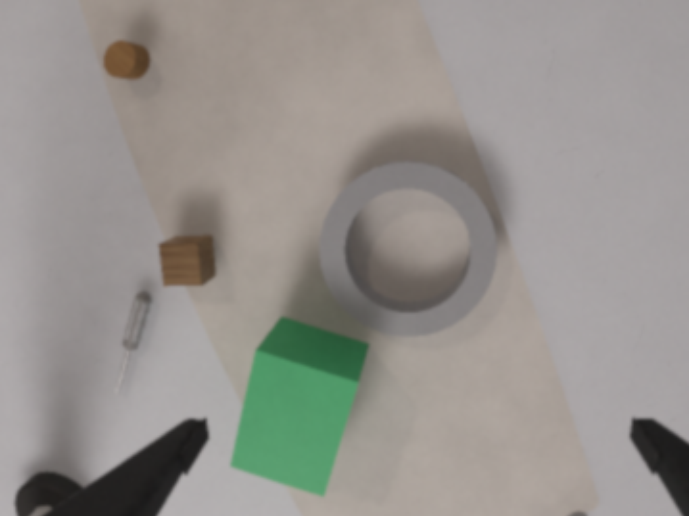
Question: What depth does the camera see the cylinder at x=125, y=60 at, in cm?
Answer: approx. 36.7 centimetres

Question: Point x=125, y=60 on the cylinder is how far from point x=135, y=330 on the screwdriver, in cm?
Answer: approx. 18.4 centimetres

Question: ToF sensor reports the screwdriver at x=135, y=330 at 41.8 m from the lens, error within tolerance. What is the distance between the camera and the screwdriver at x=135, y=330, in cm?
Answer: I think there's been a mix-up: it looks like 41.8 centimetres, not 41.8 m.

